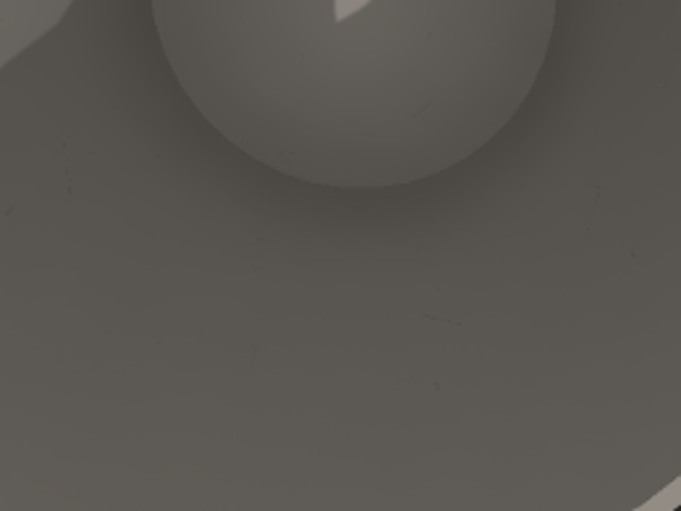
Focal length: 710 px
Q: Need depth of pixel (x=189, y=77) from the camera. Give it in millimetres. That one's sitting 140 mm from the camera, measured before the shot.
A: 140 mm
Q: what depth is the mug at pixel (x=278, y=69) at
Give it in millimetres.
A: 138 mm
